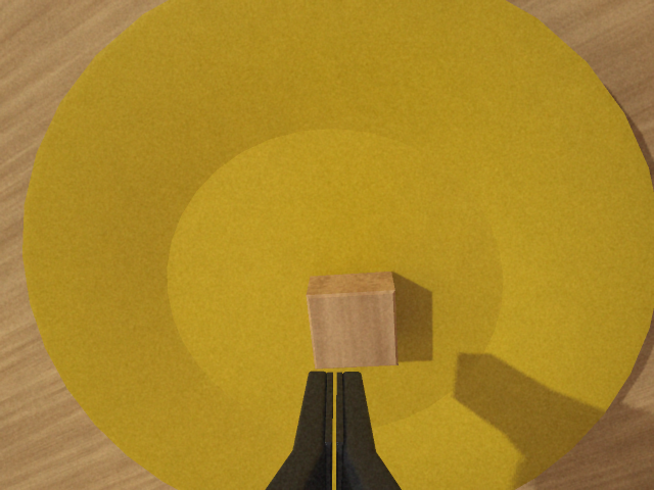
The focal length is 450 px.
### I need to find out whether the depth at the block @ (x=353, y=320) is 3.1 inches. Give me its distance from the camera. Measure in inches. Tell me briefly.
It's roughly 6.8 inches from the lens.

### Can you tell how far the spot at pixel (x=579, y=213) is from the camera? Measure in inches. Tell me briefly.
6.4 inches, roughly.

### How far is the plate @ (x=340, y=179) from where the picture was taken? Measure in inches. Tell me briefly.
I'd estimate 6.8 inches.

